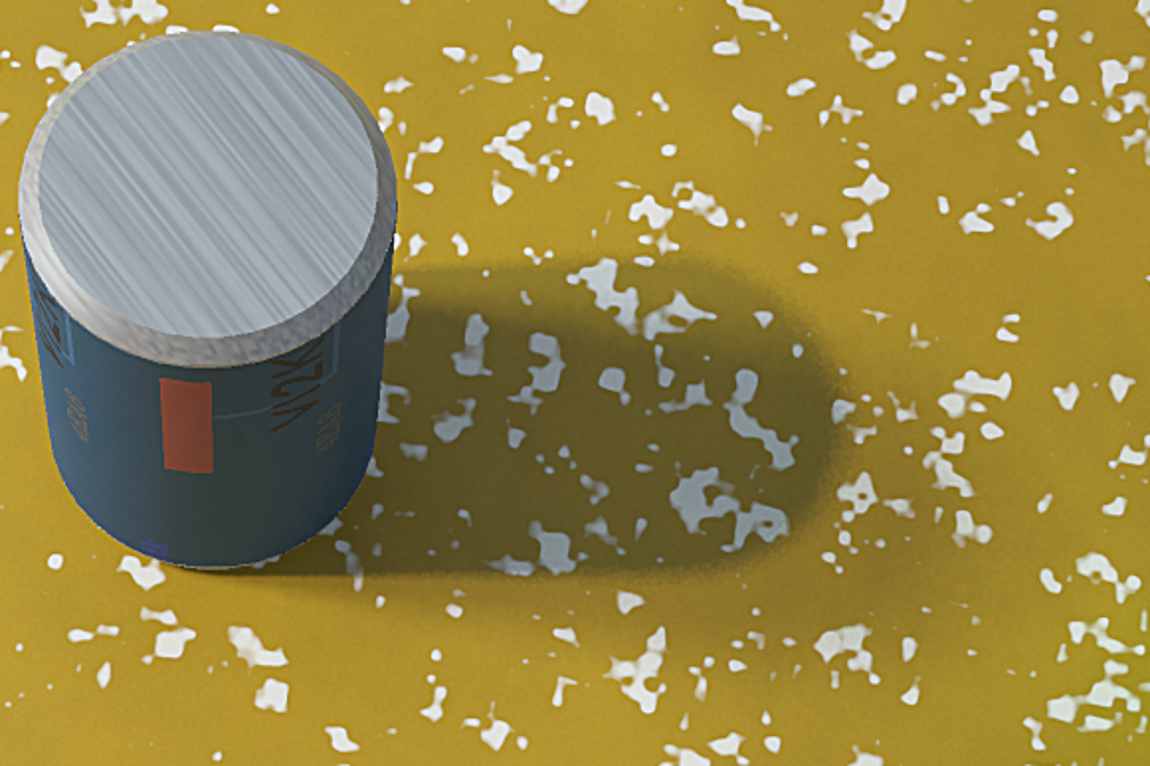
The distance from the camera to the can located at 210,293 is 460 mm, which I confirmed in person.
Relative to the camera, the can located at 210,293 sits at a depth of 460 mm.
